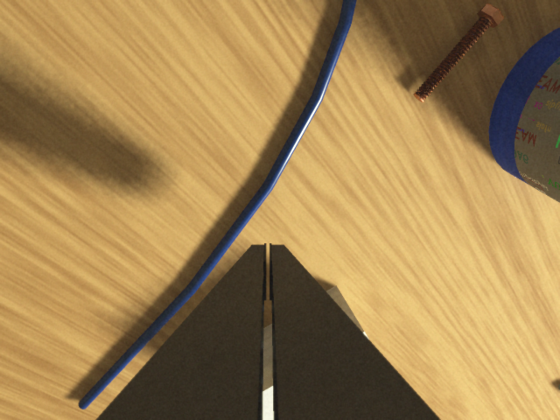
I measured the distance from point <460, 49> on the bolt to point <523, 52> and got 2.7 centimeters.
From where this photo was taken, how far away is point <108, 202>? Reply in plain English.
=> The distance between the lens and point <108, 202> is 12.3 centimeters.
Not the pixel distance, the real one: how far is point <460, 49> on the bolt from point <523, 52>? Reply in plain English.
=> Taking depth into account, point <460, 49> on the bolt and point <523, 52> are 2.7 centimeters apart.
